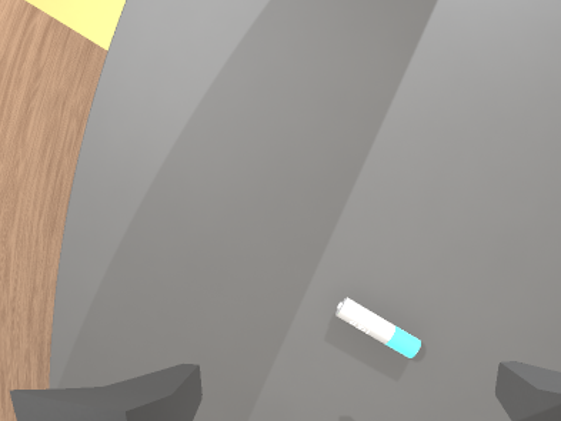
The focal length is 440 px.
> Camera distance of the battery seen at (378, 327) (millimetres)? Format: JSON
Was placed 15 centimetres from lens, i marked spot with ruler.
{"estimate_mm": 150}
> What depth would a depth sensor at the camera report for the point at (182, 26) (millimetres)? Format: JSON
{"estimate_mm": 163}
